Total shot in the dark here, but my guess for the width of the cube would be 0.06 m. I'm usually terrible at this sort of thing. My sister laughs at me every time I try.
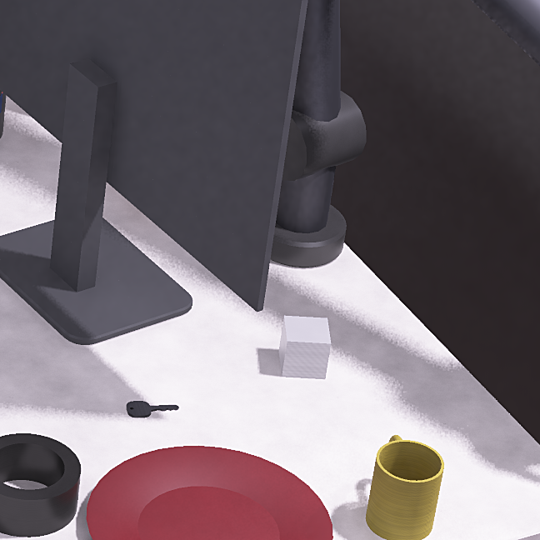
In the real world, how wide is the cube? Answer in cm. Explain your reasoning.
Distance ≈ 329.7 cm
Edges: (279, 346), (329, 349)
Size in pixels = √((329 - 279)² + (349 - 346)²) = 50 px
Focal length ≈ 3000 px
True size = distance × size in pixels / focal length = 329.7 × 50 / 3000 = 5.5 cm
